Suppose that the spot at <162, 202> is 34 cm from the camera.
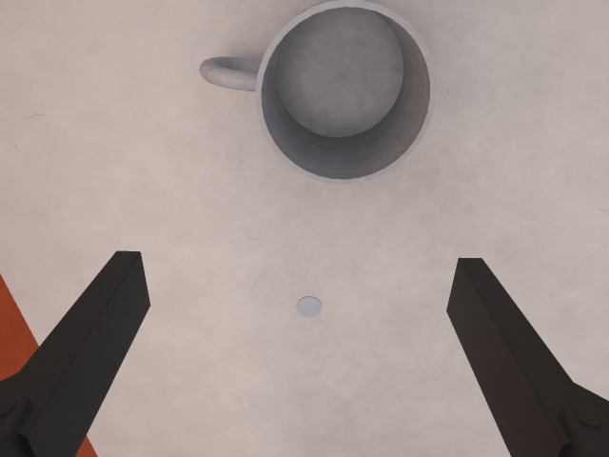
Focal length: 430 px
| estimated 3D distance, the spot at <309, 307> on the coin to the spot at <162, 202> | 15.2 cm |
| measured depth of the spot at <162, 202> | 34 cm |
